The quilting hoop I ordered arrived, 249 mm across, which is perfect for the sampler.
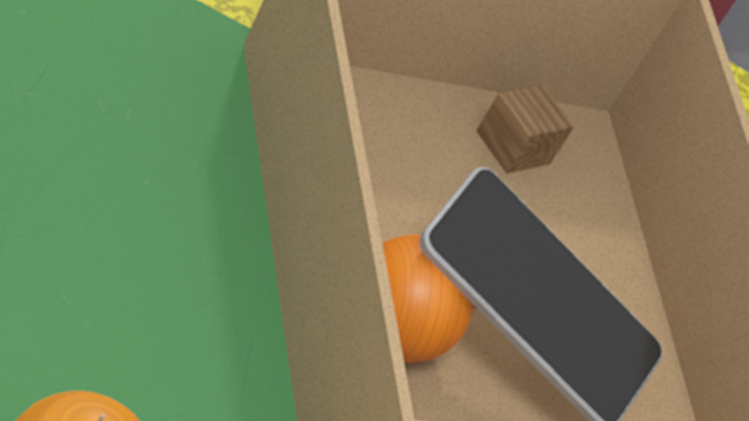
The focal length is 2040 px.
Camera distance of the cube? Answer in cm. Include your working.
Actual size ≈ 5.0 cm
Edges: (491, 153), (556, 105)
Apparent size = √((556 - 491)² + (153 - 105)²) = 81 px
Distance from the camera = focal length × actual size / apparent size = 2040 × 5.0 / 81 = 125.9 cm
